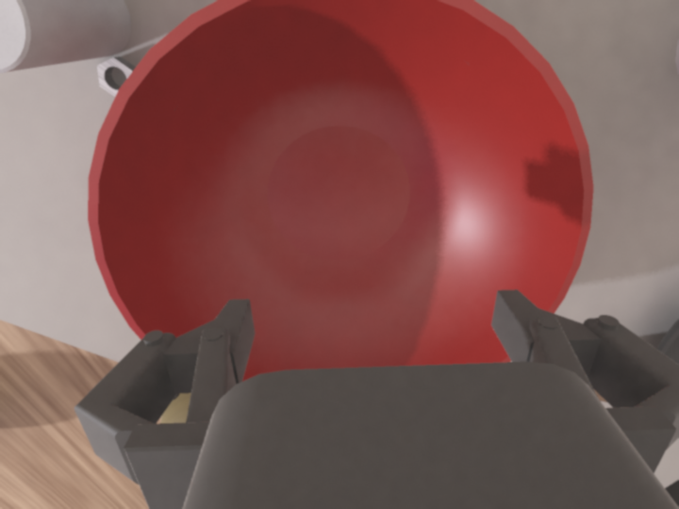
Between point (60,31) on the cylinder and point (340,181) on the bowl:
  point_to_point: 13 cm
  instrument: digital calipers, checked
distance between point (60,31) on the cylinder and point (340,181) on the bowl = 13 cm
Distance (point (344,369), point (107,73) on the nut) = 19 cm
